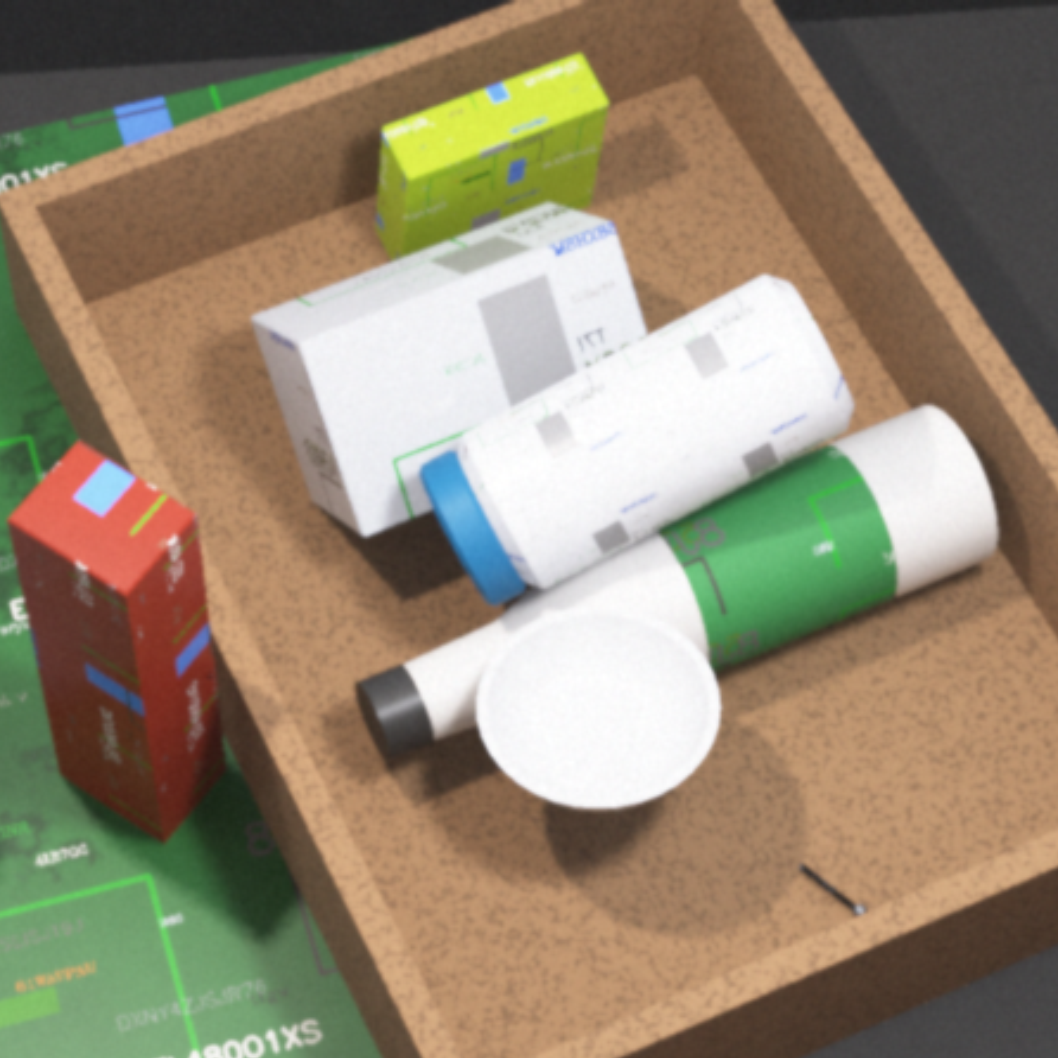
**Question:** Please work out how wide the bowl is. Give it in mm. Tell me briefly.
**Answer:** The bowl: about 81 mm.

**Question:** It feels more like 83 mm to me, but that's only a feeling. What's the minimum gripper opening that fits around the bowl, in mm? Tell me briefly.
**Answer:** Around 81 mm across.

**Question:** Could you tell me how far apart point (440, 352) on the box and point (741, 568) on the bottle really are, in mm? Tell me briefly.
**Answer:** I get 130 mm.

